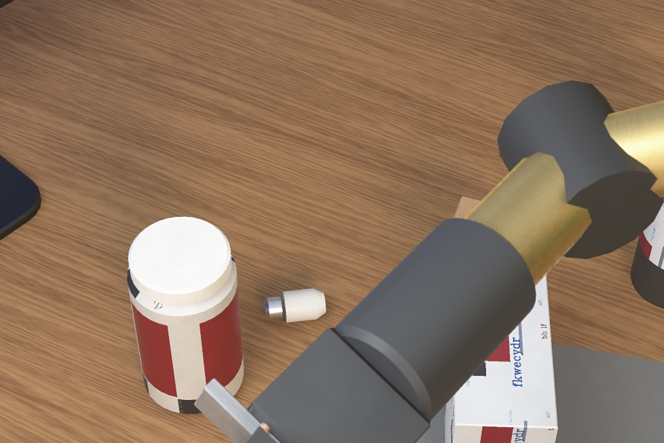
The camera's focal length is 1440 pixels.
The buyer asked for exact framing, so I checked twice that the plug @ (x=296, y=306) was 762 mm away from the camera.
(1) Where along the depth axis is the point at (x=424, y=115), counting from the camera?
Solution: approx. 880 mm
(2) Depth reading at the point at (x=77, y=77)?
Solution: approx. 902 mm
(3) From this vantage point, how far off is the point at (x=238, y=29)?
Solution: approx. 934 mm
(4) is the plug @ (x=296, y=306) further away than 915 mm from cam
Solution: no
